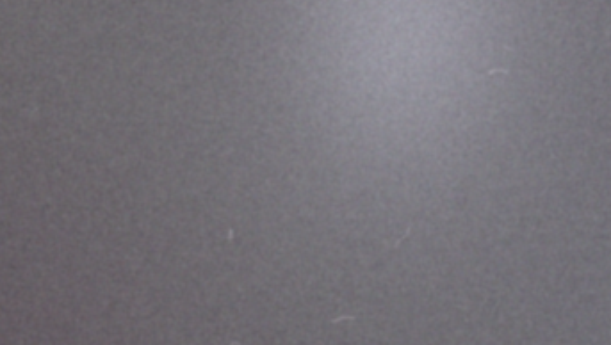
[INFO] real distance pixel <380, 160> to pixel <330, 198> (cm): 2.9
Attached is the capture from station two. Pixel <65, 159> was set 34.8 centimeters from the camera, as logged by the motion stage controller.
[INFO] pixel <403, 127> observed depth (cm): 33.4
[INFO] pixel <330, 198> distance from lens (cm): 31.8
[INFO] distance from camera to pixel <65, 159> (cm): 34.8
